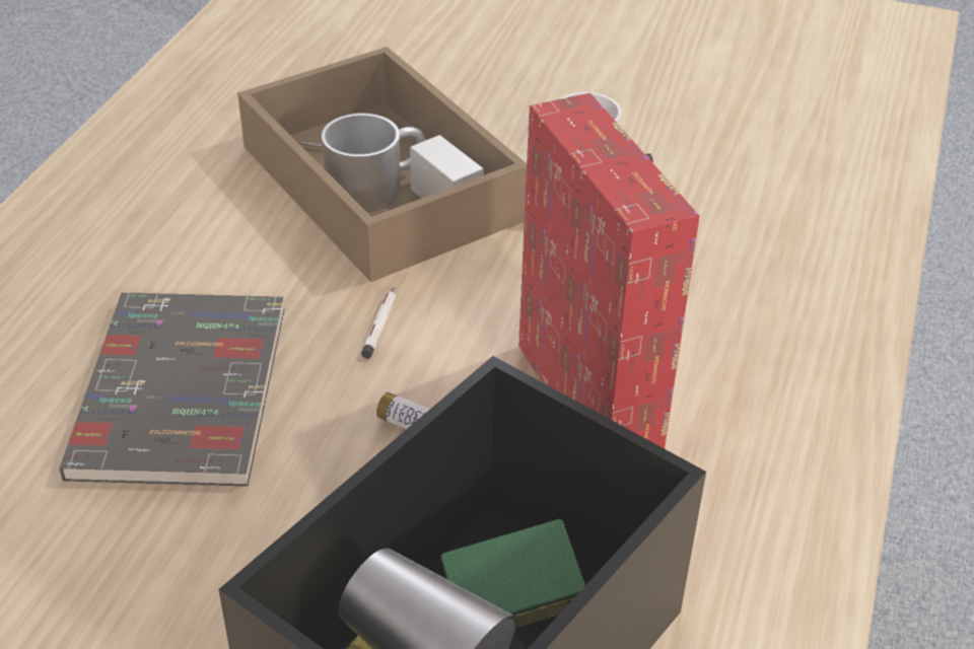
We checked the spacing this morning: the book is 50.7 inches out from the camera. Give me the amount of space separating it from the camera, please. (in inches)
50.7

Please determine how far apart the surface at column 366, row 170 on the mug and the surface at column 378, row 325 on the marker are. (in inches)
8.3

